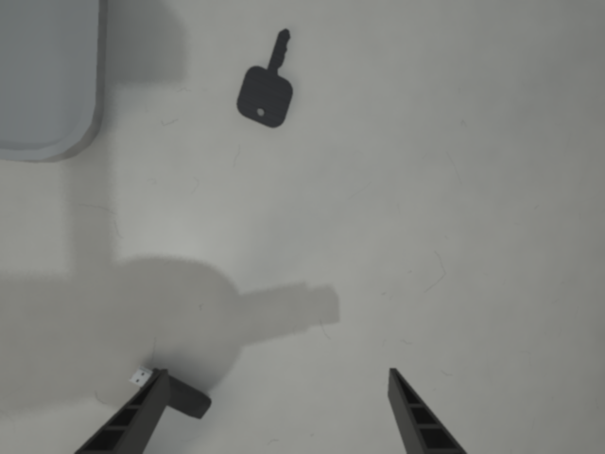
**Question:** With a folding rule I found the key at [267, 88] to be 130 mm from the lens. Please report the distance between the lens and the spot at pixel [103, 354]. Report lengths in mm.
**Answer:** 122 mm

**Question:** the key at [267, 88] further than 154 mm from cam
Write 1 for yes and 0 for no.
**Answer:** 0

